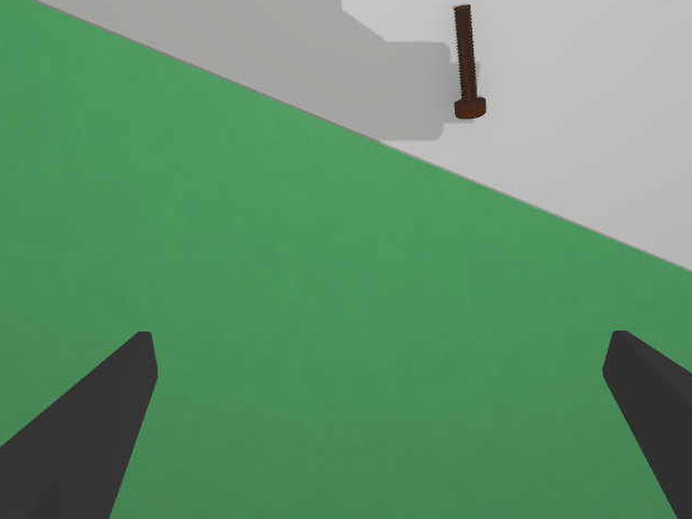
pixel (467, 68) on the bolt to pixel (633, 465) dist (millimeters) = 1577
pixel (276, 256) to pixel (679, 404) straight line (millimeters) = 1151
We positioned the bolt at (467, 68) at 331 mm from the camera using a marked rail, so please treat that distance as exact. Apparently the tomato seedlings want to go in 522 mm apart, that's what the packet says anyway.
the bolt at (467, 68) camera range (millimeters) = 331
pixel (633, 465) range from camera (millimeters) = 1557
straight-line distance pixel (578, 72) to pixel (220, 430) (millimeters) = 1353
